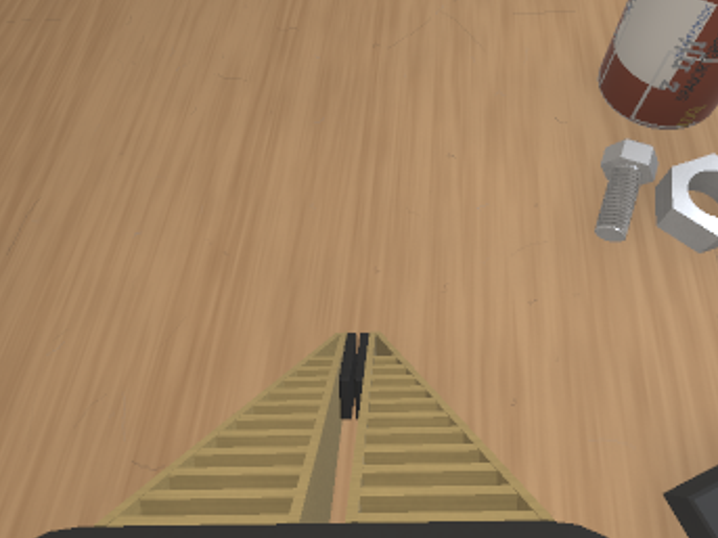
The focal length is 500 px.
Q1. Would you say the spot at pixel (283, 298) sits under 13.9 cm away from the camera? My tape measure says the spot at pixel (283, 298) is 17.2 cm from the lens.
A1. No.

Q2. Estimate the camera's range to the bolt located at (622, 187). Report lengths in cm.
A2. 15.4

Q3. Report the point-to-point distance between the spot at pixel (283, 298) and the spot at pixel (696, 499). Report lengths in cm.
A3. 12.4

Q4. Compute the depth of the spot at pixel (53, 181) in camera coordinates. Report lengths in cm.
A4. 20.3

